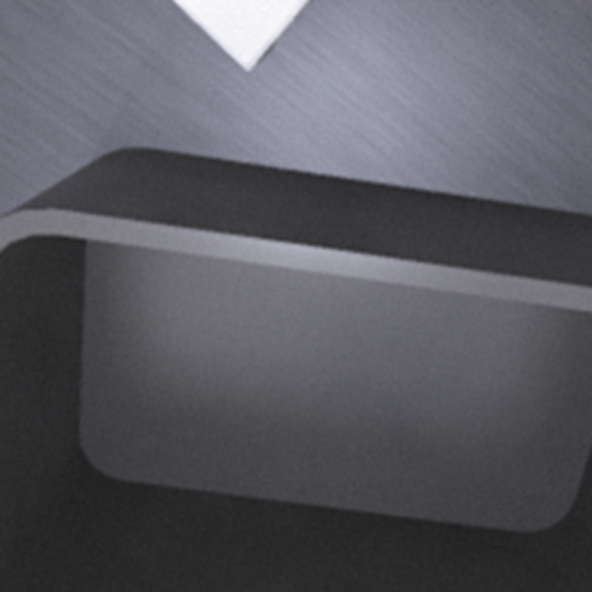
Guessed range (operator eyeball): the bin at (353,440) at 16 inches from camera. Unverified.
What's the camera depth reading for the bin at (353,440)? approx. 11.1 inches
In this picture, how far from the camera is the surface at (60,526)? approx. 9.9 inches
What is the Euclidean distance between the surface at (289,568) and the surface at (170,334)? approx. 3.3 inches
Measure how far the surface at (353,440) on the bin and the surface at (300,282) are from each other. approx. 2.3 inches
